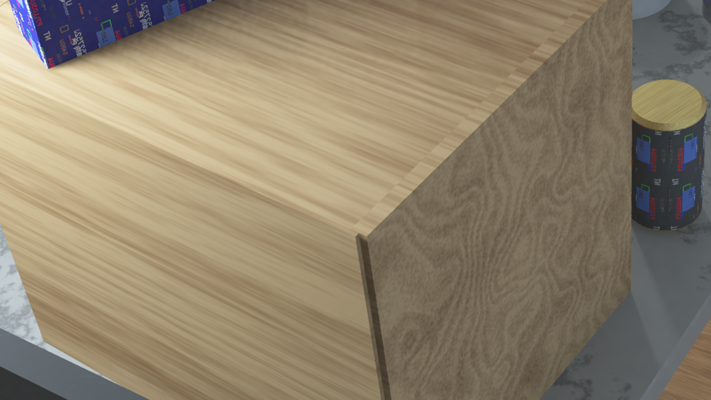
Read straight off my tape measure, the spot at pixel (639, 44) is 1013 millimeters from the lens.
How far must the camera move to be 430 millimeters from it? It works out to 583 millimeters.
